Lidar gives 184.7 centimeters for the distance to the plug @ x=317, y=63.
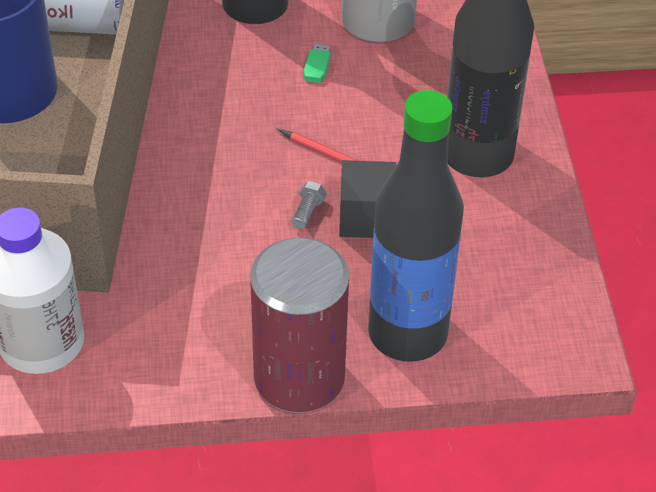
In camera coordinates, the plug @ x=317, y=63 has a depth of 184.7 centimeters.
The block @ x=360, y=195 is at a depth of 164.3 centimeters.
